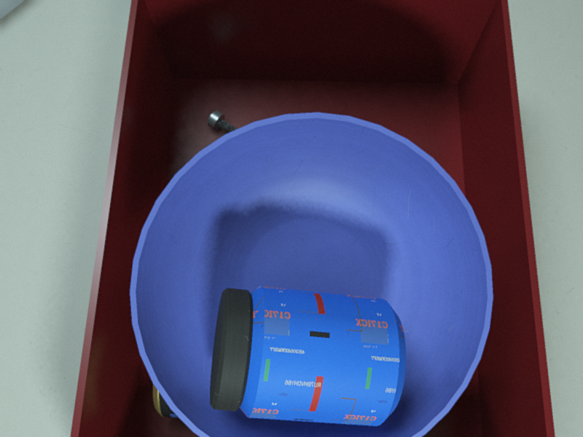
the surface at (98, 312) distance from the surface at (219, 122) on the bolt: 8.3 in.
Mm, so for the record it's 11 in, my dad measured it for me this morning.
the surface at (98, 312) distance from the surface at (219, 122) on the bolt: 11 in.
